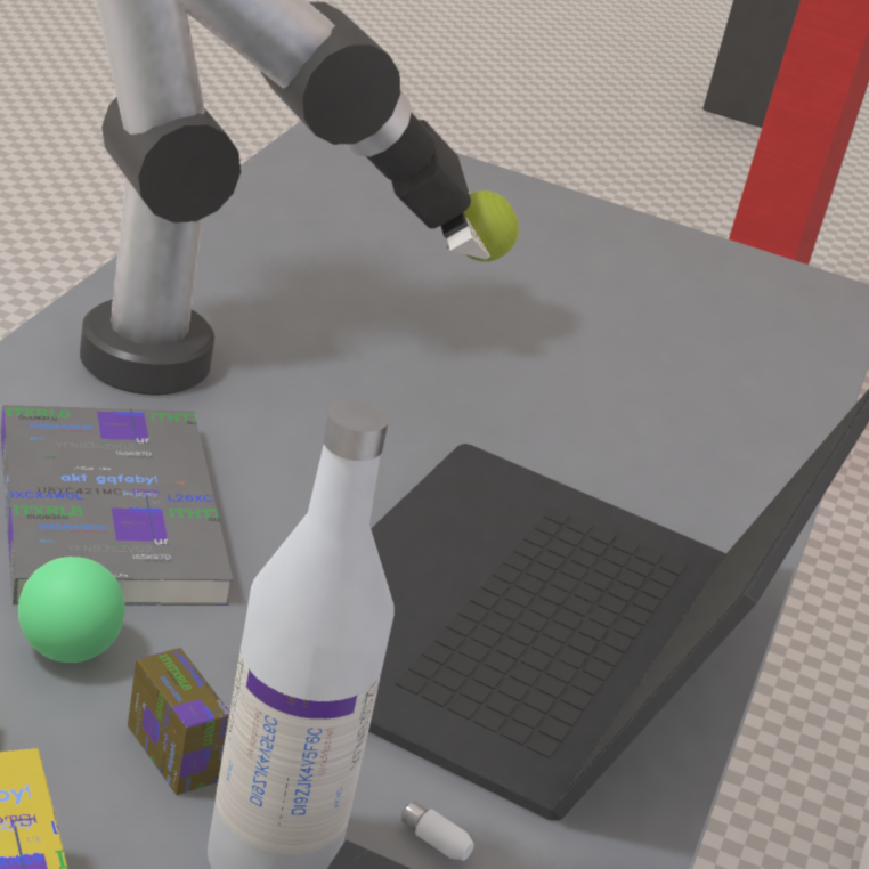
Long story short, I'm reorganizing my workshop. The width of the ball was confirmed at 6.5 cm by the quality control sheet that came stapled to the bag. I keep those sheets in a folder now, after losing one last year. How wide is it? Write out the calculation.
Actual size: about 6.5 cm (from the question)
There's nothing to calculate: the width is 6.5 cm.
